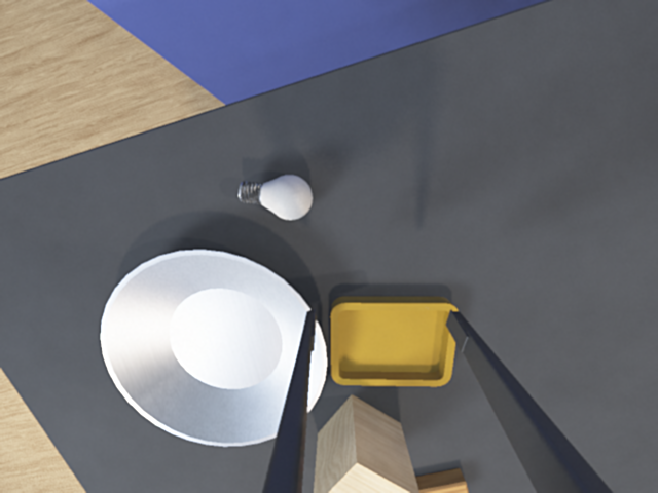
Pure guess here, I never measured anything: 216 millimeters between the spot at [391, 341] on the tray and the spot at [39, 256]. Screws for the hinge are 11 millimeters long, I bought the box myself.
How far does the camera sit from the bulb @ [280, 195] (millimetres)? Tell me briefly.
I'd estimate 139 millimeters.
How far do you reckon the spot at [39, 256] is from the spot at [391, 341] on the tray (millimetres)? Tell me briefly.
approx 279 millimeters
